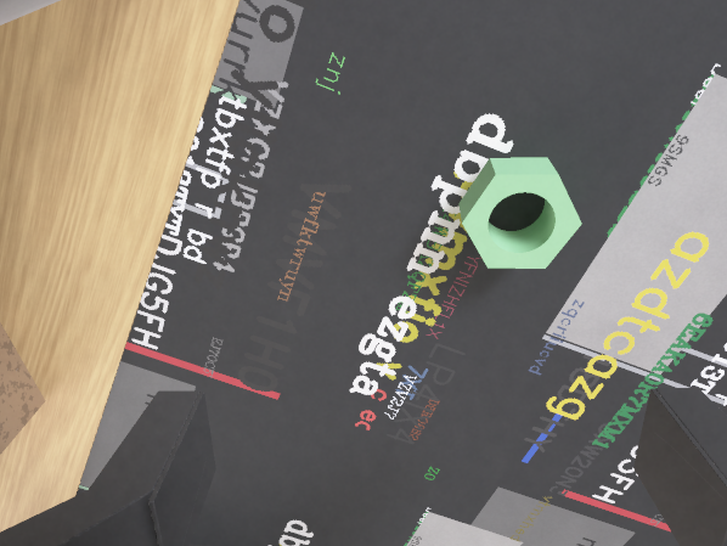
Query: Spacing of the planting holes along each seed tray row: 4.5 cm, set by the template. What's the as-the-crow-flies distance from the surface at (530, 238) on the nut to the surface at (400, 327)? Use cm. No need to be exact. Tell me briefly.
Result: About 5 cm, straight-line.
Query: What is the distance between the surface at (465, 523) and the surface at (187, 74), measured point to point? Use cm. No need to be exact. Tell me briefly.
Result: roughly 18 cm
